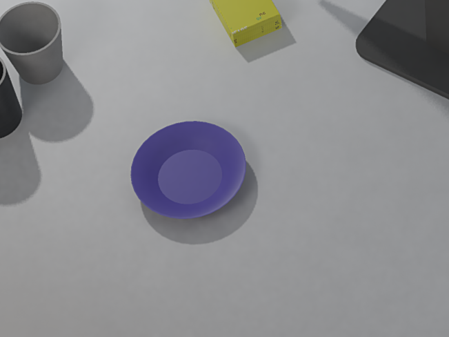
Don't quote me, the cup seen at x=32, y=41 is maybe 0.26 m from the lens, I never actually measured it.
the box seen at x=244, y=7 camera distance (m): 2.25
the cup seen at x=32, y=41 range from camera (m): 2.29
